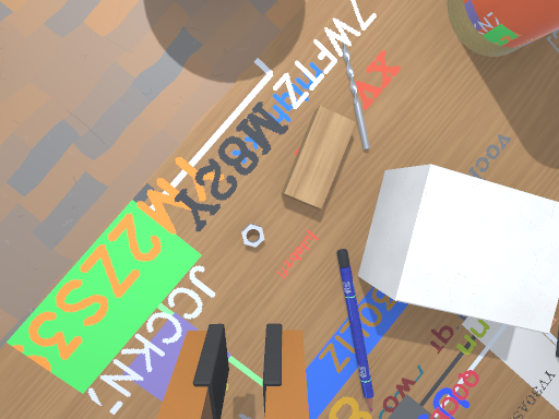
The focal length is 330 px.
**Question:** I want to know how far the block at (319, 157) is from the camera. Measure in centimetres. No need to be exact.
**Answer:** 20 cm

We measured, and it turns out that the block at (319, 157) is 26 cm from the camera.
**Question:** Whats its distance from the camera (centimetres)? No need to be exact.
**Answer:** 26 cm

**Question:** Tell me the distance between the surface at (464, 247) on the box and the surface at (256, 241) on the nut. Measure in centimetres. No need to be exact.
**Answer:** 15 cm

